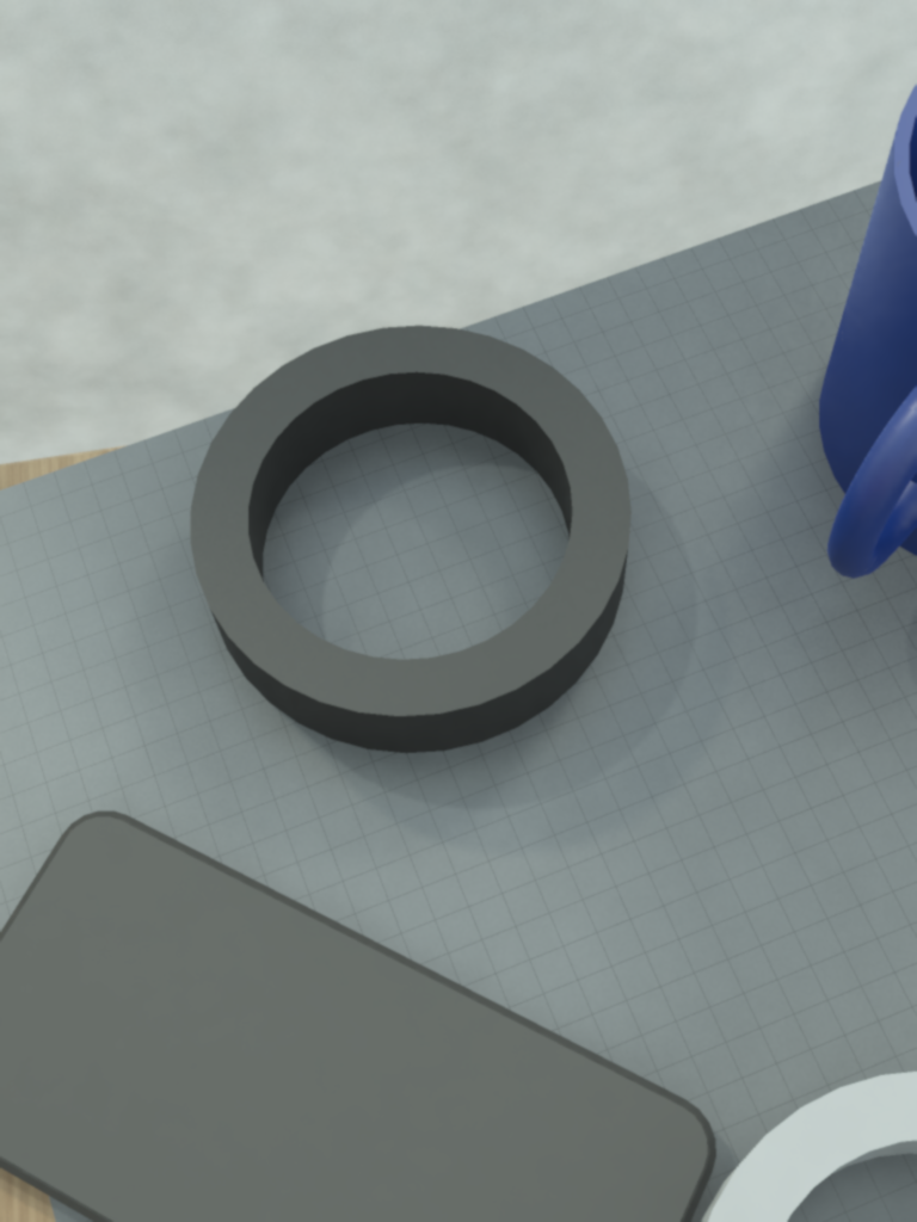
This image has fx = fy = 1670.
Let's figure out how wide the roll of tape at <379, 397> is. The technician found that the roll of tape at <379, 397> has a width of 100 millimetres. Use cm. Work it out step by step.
Real size ~ 10.0 cm (from the question)
So the width is 10.0 cm.
